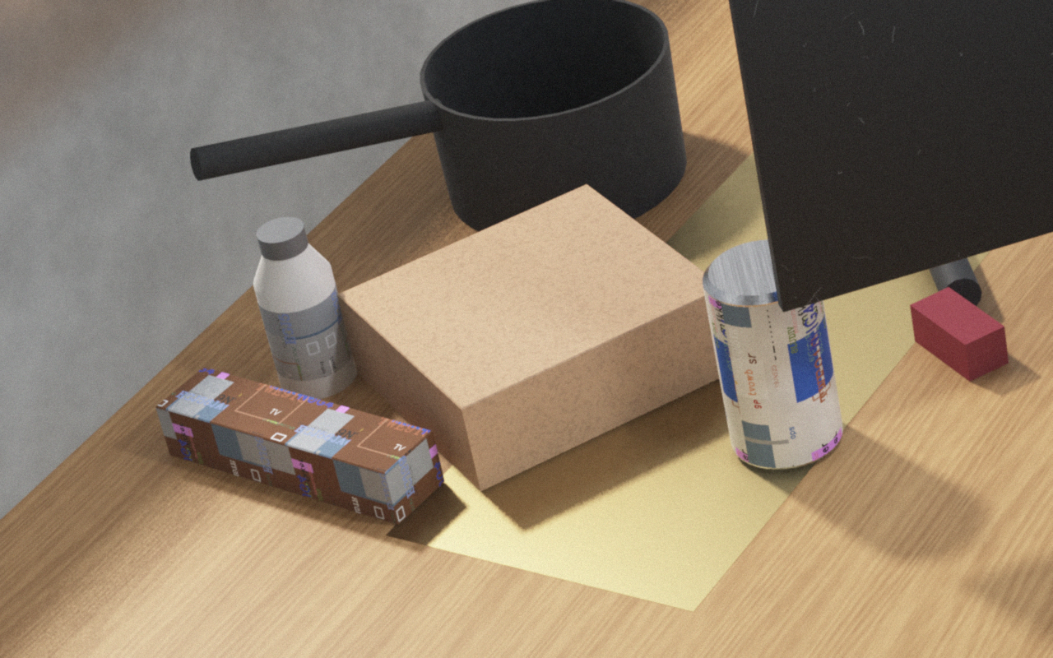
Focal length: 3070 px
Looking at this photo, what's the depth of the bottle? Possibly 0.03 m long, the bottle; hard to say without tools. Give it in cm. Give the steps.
True size ≈ 11.8 cm
Edge pixels: (277, 219), (324, 397)
Apparent size = √((324 − 277)² + (397 − 219)²) = 184 px
Depth = focal length × true size ÷ apparent size = 3070 × 11.8 ÷ 184 = 196.9 cm
